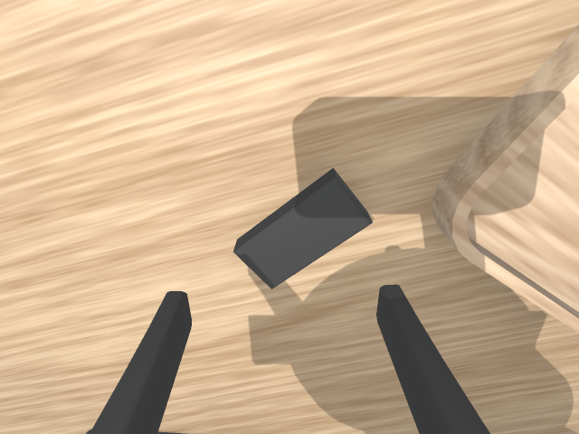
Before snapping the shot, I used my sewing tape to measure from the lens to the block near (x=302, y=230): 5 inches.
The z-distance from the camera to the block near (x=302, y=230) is 5 inches.
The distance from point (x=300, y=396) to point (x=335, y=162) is 5 inches.
